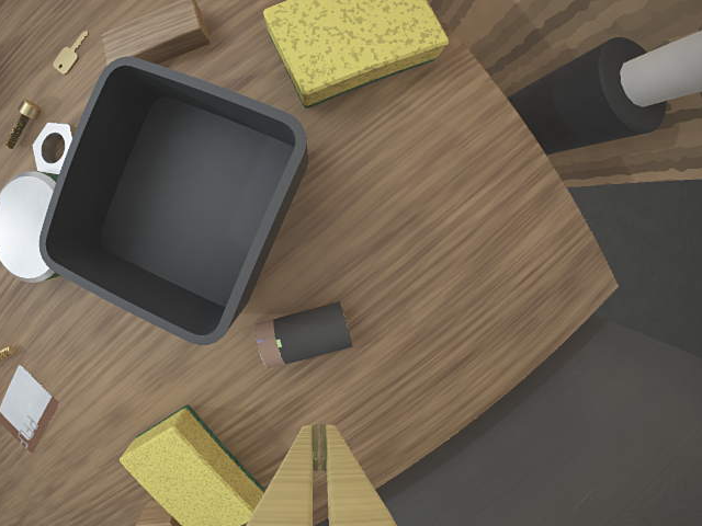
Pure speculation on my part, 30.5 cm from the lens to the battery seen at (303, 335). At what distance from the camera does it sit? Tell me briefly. I'd say 26.3 cm.
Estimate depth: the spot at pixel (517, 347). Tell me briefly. Close to 31.4 cm.
